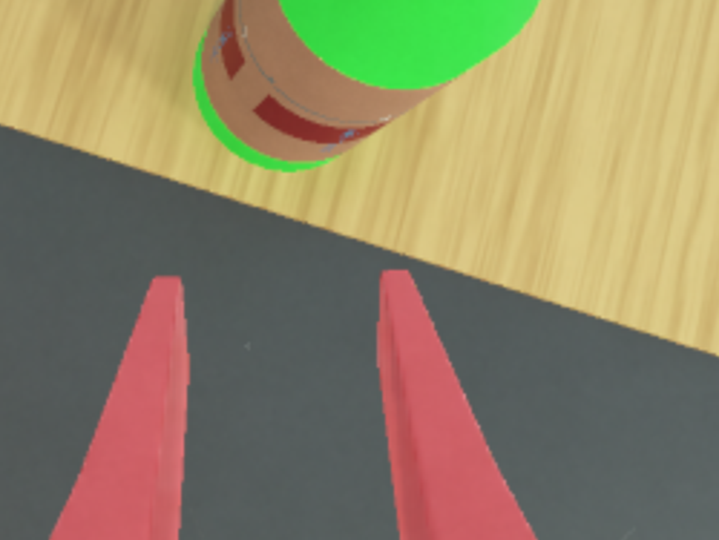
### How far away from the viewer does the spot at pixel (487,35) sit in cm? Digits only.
22.9

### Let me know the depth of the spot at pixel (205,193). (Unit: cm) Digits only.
33.7

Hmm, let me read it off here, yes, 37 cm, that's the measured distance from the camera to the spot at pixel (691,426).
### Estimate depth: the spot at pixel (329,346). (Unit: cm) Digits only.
34

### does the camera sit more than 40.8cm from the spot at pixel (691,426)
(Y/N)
N

